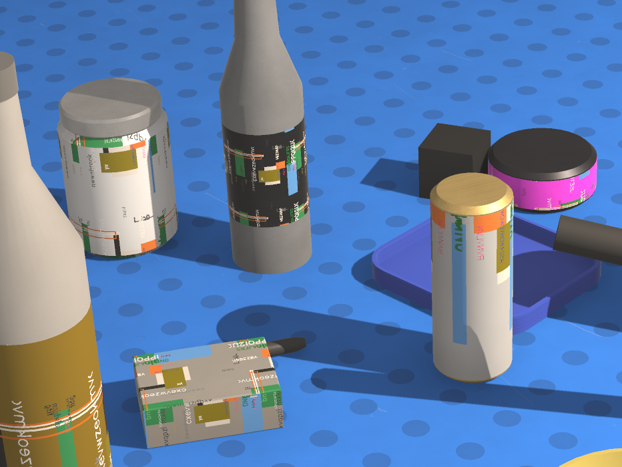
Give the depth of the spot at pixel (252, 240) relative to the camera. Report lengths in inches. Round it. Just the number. 51
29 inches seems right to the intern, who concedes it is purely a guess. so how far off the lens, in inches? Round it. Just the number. 51
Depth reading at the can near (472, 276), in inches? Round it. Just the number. 44
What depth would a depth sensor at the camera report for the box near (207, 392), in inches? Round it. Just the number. 44
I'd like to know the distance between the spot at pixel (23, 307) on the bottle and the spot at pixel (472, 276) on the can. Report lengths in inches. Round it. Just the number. 12
